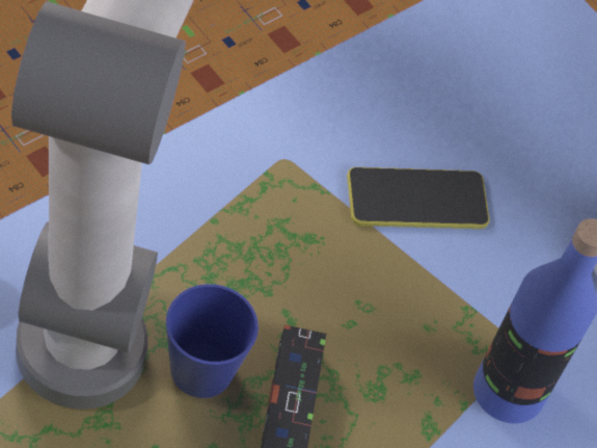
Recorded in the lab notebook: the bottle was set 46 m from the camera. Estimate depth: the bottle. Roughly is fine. I think there's been a mix-up: it looks like 1.7 m, not 46 m.
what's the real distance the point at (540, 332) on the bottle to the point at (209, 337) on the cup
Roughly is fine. 0.3 m.
